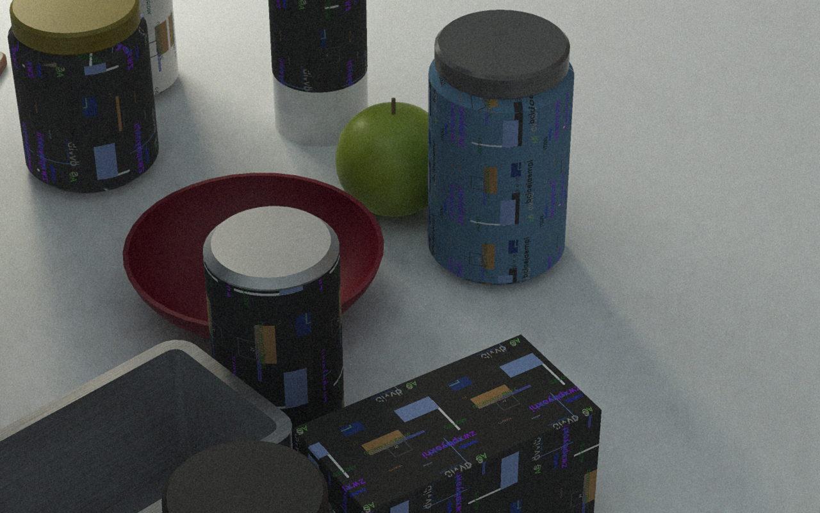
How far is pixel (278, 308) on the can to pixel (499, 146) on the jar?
7.3 inches
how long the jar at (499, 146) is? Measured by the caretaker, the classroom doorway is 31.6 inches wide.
6.1 inches
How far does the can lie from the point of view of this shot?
36.3 inches
